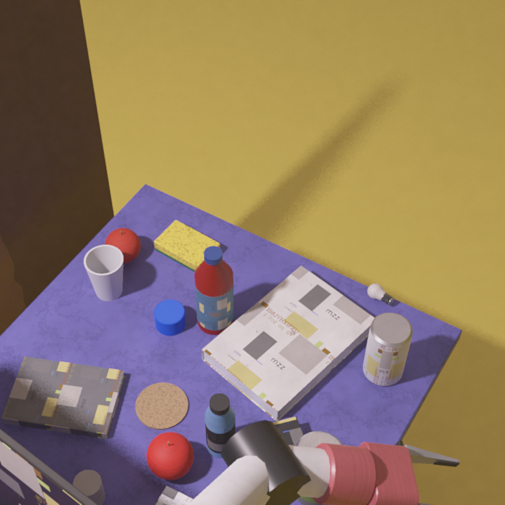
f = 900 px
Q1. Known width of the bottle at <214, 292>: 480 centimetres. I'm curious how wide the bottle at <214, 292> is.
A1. 480 centimetres can't be right. It looks like about 6 centimetres.

